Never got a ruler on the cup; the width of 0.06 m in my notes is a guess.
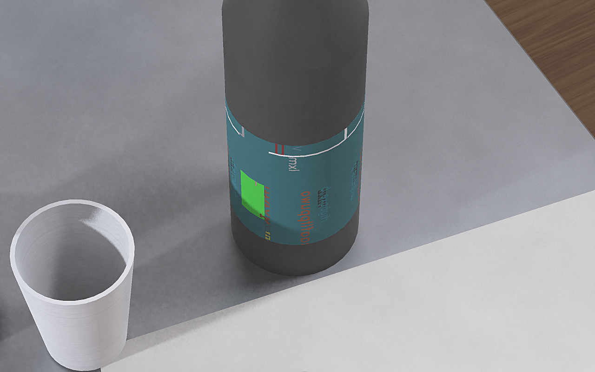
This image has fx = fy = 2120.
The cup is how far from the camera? Its depth is about 1.39 m.
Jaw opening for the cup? Something like 0.07 m.
